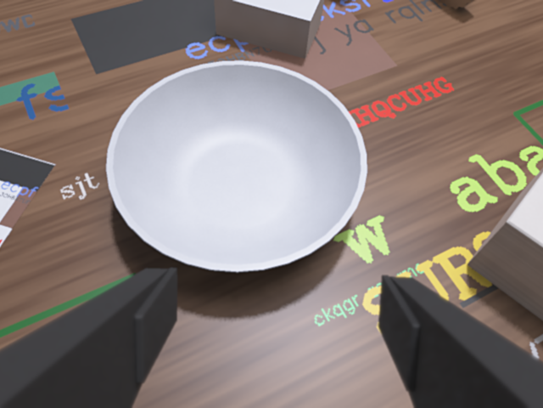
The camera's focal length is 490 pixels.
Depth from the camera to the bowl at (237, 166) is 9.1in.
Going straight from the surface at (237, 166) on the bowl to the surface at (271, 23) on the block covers 3.4in.
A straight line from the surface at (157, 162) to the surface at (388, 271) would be 4.4in long.
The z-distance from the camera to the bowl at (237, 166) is 9.1in.
